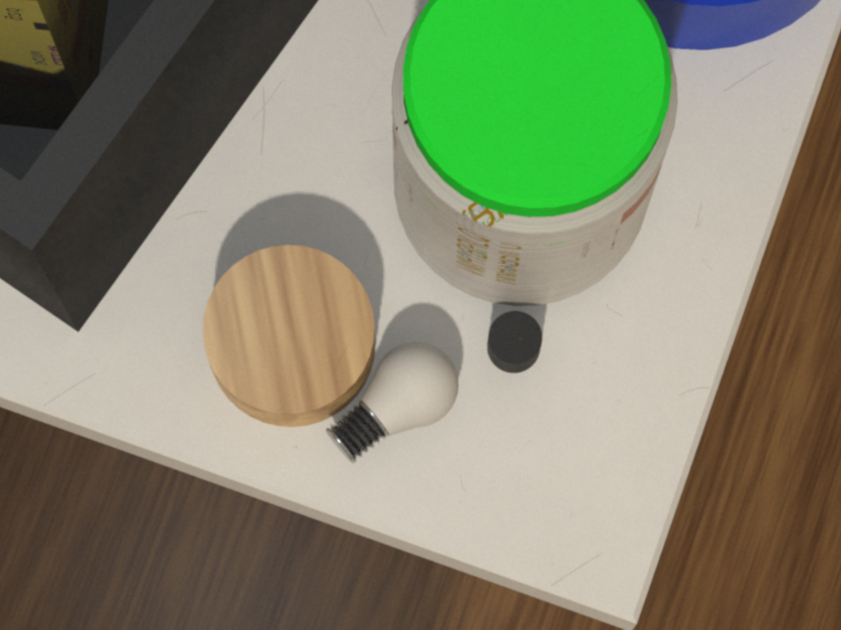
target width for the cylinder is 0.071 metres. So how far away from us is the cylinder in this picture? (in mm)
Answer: 934
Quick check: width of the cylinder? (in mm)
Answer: 51
